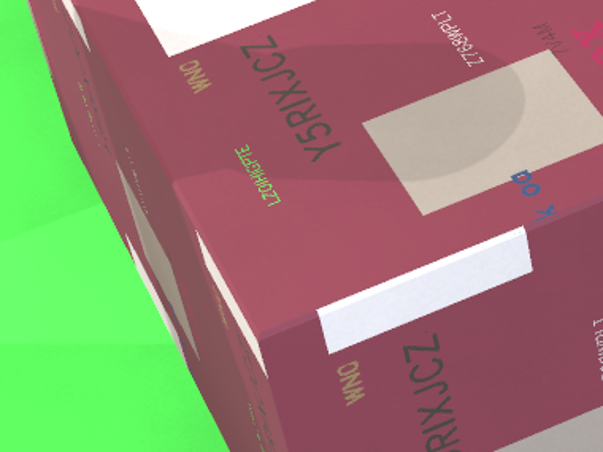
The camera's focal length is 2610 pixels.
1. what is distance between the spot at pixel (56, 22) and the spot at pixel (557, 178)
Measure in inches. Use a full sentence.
Measured point to point, the spot at pixel (56, 22) and the spot at pixel (557, 178) are 5.6 inches apart.
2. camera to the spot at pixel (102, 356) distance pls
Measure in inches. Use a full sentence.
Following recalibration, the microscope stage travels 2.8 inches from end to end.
The spot at pixel (102, 356) is at a depth of 21.4 inches.
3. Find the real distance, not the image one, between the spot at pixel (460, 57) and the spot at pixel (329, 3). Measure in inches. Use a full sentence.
Measured point to point, the spot at pixel (460, 57) and the spot at pixel (329, 3) are 1.2 inches apart.
